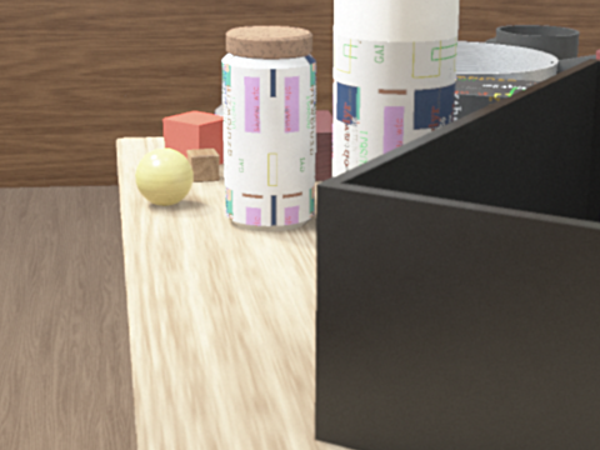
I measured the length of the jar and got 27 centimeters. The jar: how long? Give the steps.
True size ≈ 27.0 cm (as stated)
No estimate is needed, so the answer is 27.0 cm.
